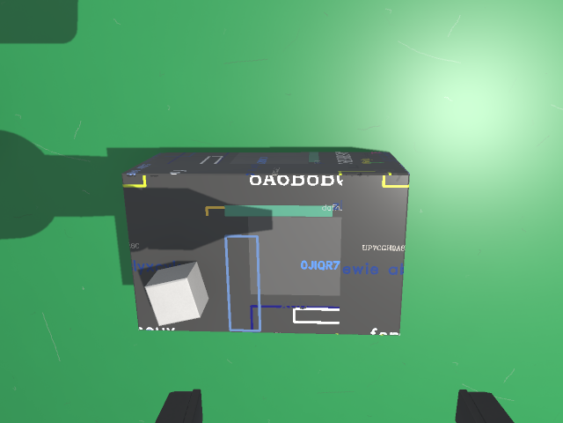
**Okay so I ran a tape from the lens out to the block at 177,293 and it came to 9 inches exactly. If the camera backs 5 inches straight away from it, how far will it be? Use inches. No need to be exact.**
14 inches

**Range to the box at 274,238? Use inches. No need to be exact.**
9 inches

